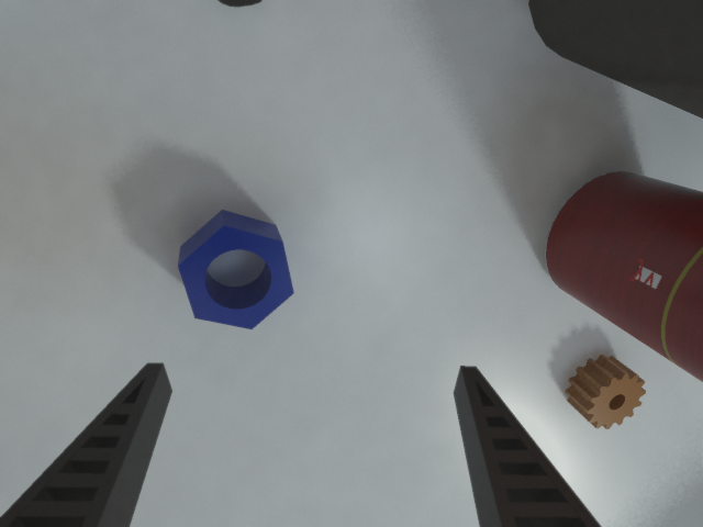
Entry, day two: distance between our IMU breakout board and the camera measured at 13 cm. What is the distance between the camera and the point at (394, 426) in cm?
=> 25.8 cm.
